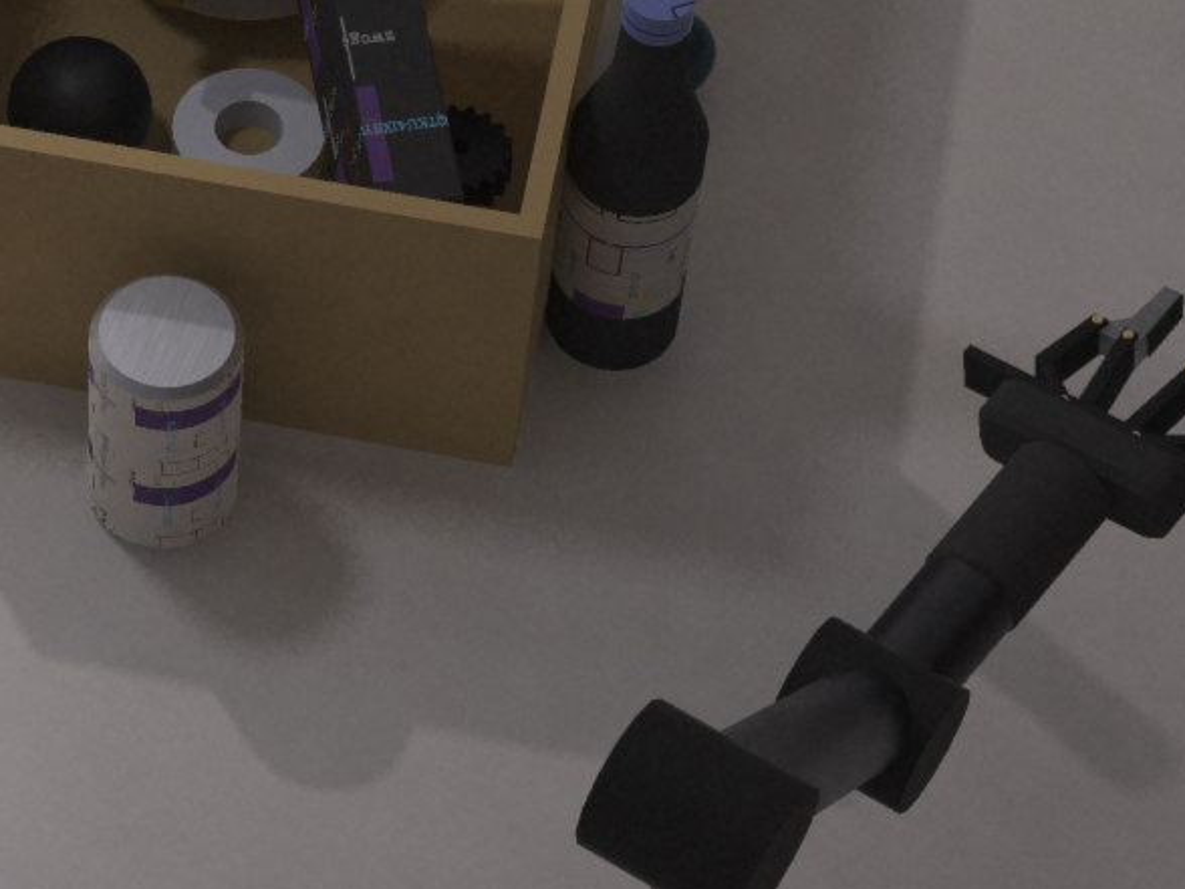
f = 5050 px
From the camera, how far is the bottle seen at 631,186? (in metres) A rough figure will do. 2.2m
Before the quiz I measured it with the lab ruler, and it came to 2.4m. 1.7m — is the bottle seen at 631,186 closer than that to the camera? No
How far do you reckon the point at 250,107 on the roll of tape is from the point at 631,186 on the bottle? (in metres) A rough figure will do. 0.3m
